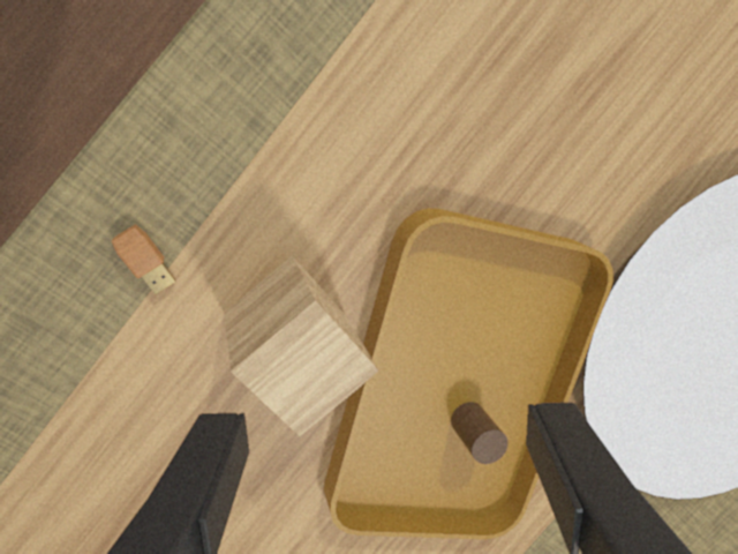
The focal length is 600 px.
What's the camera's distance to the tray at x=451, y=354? 14.4 inches
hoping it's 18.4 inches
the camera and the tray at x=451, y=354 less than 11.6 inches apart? no
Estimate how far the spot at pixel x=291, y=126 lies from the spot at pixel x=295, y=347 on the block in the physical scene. 4.4 inches
